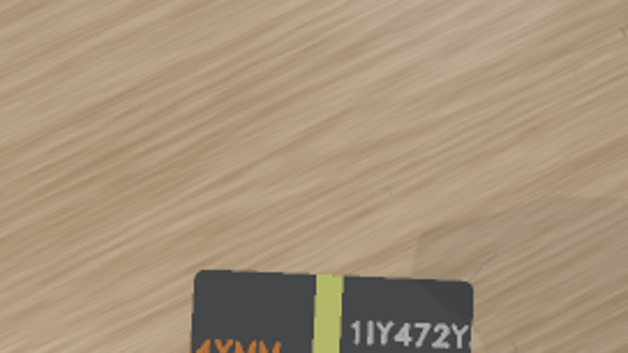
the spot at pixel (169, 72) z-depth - 8.4 inches
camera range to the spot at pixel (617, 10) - 8.1 inches
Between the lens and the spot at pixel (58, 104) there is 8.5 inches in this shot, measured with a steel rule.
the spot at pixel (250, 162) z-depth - 8.3 inches
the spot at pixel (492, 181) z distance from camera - 8.1 inches
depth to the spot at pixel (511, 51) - 8.2 inches
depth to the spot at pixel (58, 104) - 8.5 inches
